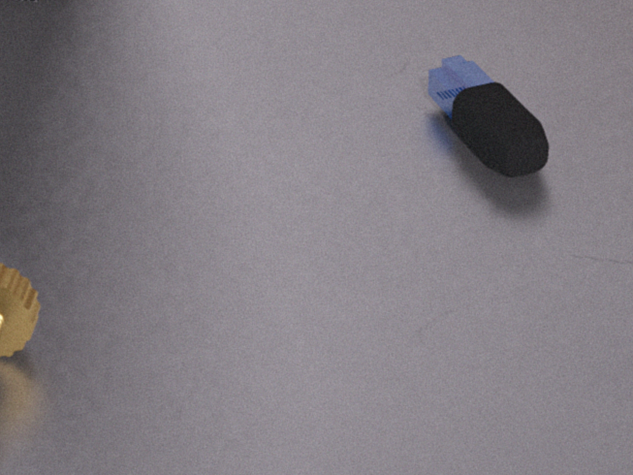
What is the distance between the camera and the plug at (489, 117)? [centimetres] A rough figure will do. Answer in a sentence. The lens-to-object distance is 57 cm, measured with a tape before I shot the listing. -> It's 57 cm away.
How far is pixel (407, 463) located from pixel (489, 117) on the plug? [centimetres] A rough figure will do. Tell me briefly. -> Straight line: 12 cm.
